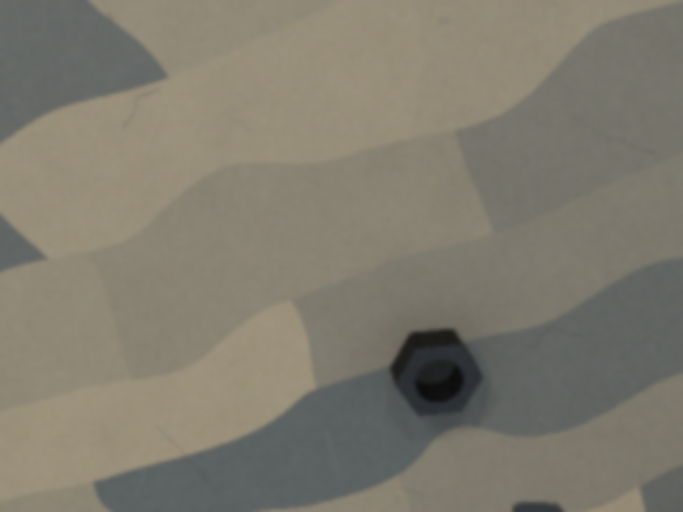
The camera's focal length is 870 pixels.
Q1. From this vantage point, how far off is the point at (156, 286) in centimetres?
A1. I'd say 21.4 centimetres.

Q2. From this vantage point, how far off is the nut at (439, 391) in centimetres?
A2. About 22.6 centimetres from the camera.

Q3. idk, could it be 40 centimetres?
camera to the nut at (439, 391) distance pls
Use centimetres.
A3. Roughly 22.6 centimetres.

